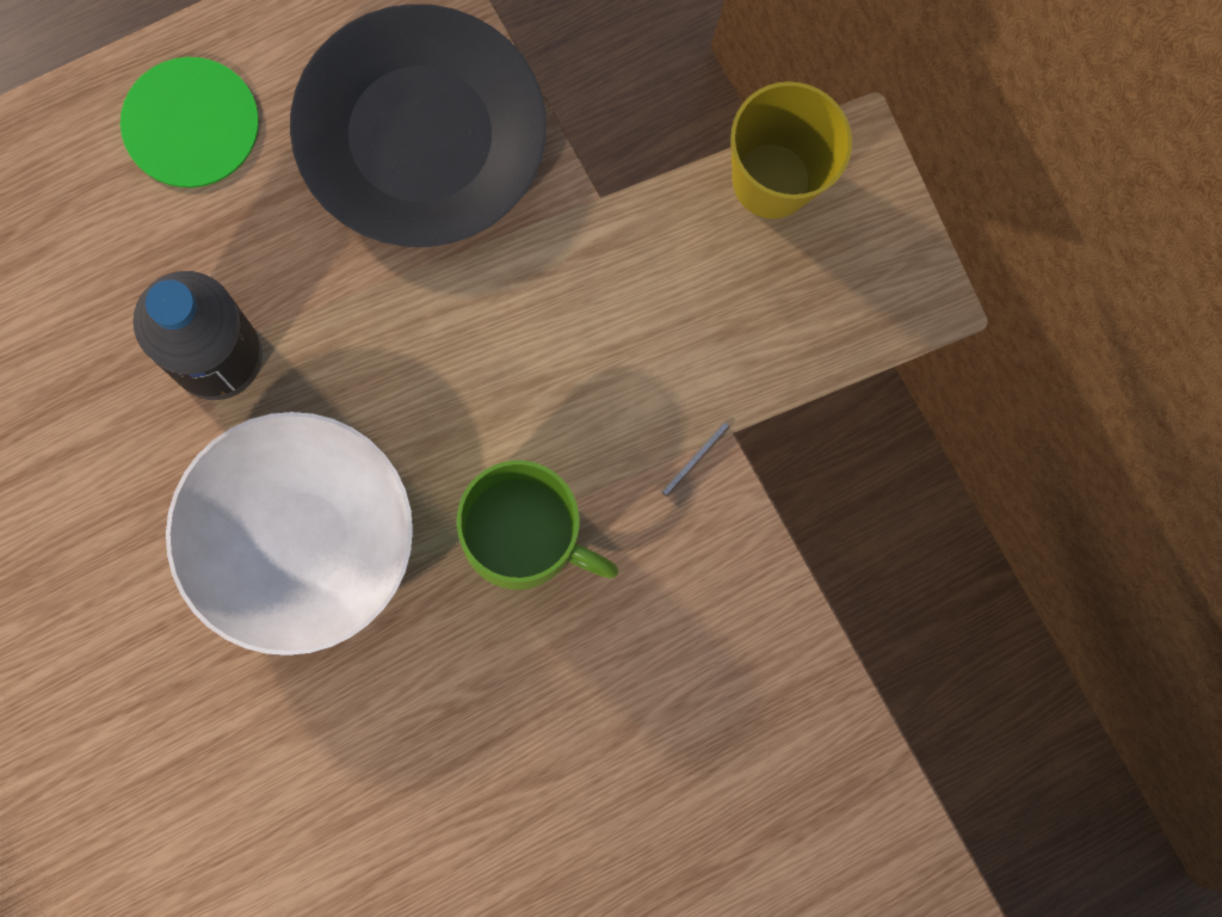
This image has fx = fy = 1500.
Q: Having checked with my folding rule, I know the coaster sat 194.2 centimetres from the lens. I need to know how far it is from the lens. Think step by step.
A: Depth ~ 194.2 cm (as stated)
There's nothing to calculate: the depth is 194.2 cm.
